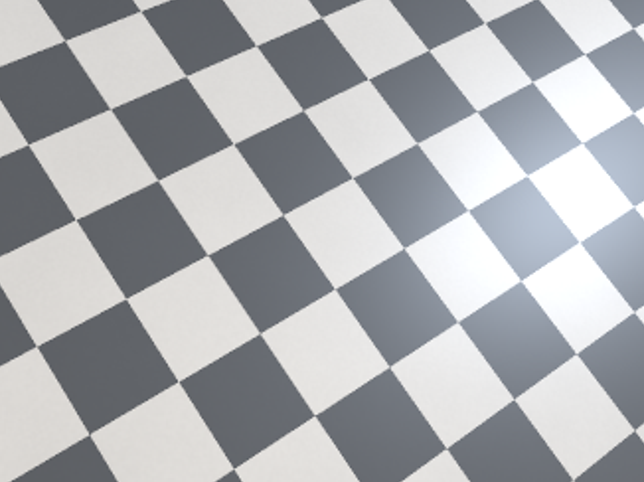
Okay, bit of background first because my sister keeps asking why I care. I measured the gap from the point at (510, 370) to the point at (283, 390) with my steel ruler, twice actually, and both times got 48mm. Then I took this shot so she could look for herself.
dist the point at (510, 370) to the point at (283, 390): 48mm.
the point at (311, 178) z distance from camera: 172mm.
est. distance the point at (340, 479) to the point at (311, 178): 62mm.
